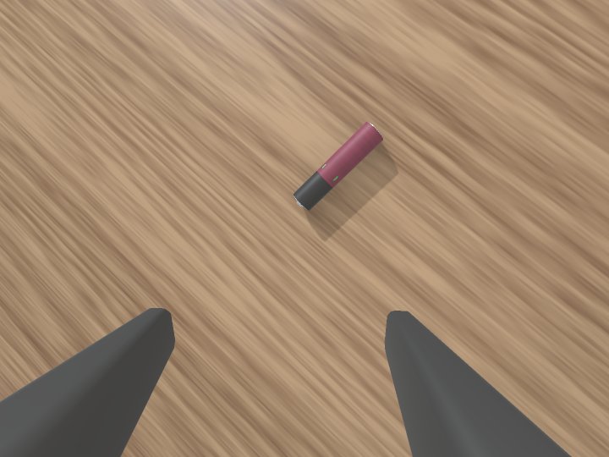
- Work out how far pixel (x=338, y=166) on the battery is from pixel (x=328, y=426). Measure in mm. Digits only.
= 120
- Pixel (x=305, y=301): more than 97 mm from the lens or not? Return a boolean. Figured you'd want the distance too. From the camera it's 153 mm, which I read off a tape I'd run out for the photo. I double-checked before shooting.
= true
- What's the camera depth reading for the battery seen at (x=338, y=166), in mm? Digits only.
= 137
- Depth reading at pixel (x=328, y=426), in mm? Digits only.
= 153
